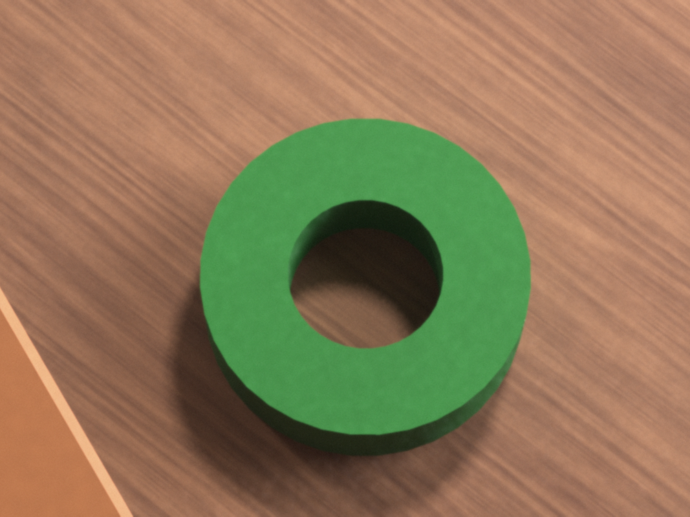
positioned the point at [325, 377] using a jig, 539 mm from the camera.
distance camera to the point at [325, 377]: 539 mm
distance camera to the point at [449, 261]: 547 mm
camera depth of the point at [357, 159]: 553 mm
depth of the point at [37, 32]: 582 mm
